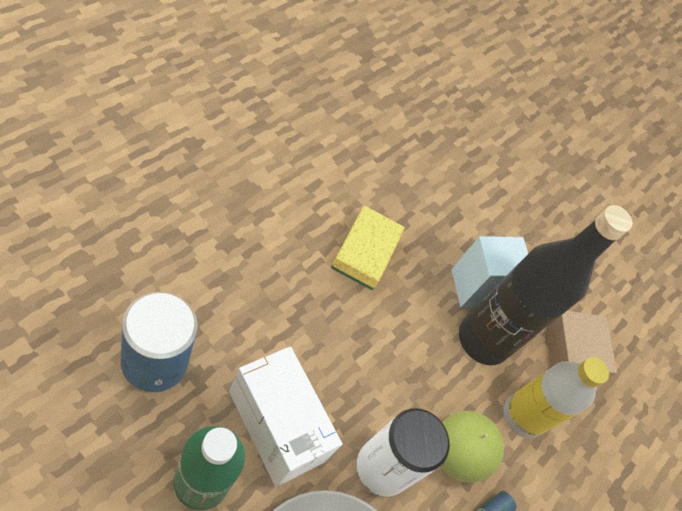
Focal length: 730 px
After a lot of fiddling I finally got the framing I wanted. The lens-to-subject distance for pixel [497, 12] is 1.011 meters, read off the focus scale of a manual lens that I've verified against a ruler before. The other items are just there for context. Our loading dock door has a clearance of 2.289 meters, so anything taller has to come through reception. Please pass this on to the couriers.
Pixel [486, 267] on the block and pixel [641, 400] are 0.228 meters apart.
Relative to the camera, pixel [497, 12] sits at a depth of 1.011 meters.
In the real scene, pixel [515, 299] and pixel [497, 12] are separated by 0.533 meters, point to point.
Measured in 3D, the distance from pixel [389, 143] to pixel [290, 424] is 0.379 meters.
